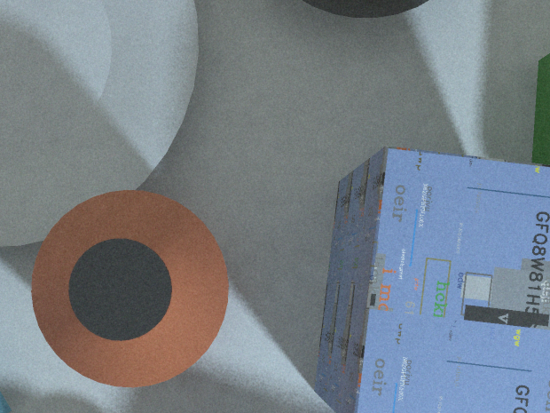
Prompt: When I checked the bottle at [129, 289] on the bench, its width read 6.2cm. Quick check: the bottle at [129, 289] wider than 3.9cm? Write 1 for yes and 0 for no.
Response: 1

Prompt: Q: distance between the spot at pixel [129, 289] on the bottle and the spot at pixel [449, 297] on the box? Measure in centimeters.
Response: about 9.6cm

